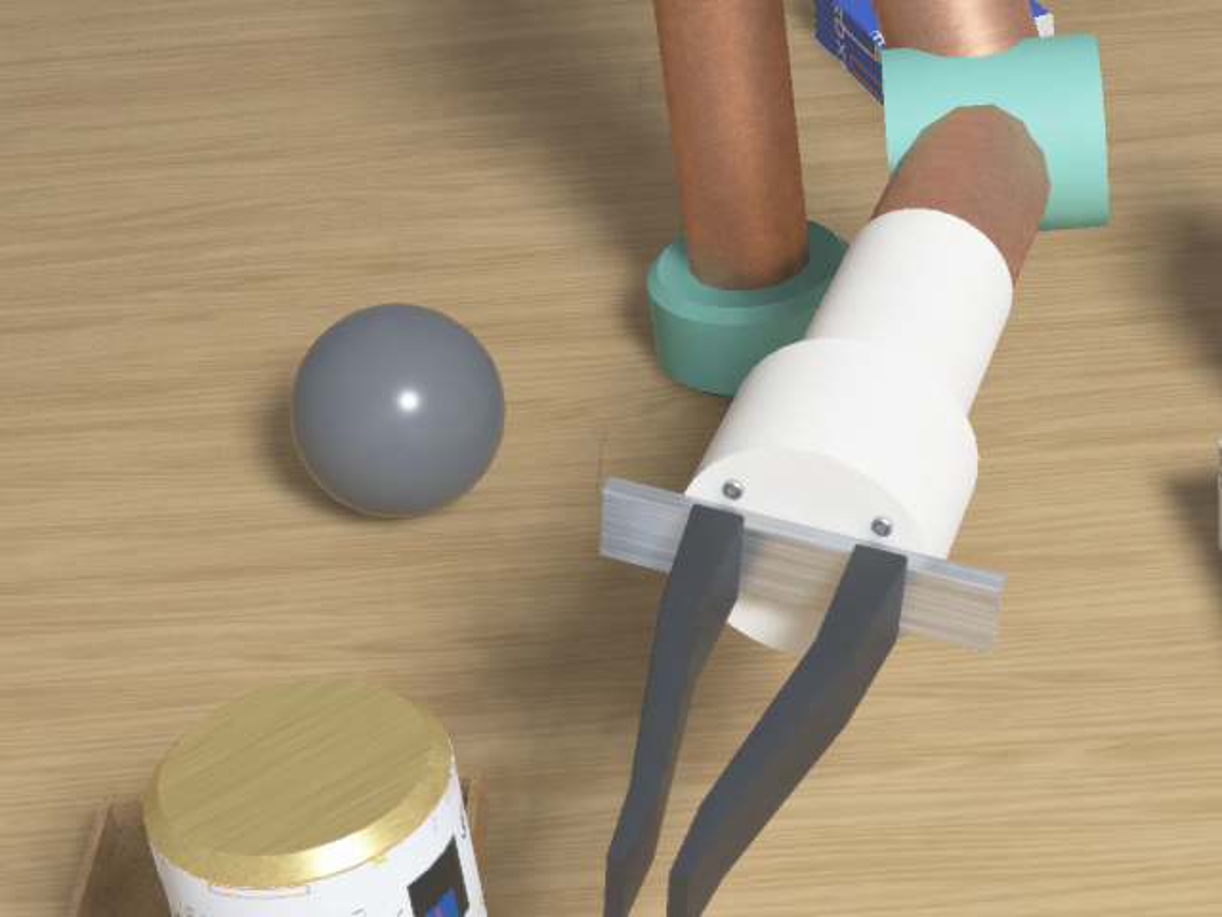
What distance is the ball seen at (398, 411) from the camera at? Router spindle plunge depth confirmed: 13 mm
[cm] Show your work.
Physical span ≈ 6.5 cm
Edge pixels: (289, 410), (505, 410)
Span in the image = 505 − 289 = 216 px
Focal length ≈ 2850 px
Distance = focal length × physical span / span in the image = 2850 × 6.5 / 216 = 85.8 cm
